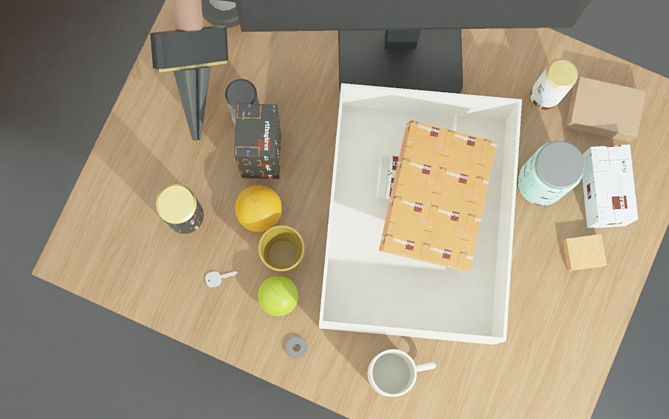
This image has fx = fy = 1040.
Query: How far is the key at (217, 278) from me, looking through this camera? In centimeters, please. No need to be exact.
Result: 179
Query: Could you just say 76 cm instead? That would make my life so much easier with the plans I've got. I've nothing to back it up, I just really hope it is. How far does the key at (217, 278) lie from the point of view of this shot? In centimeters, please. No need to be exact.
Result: 179
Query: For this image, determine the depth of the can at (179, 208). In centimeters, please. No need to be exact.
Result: 169
